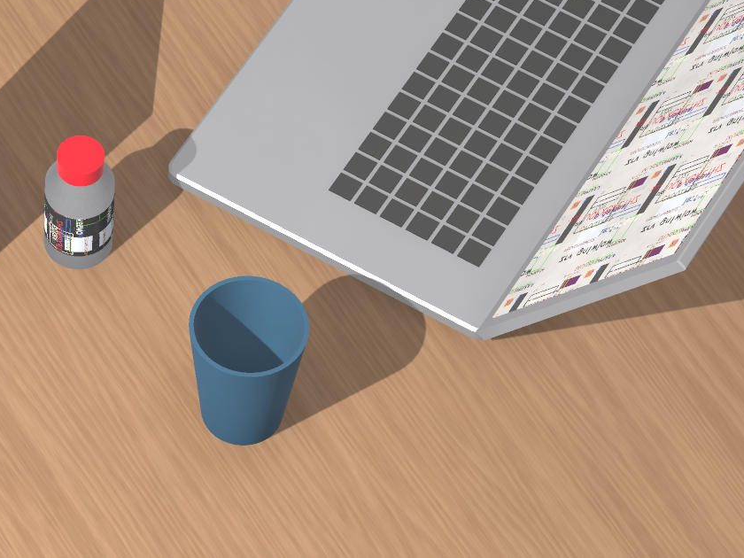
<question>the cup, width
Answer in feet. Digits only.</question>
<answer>0.2</answer>
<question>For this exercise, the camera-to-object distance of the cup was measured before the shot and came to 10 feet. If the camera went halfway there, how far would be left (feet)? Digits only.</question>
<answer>5</answer>
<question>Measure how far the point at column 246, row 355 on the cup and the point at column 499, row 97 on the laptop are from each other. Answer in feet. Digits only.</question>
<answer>0.9</answer>
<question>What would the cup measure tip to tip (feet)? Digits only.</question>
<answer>0.3</answer>
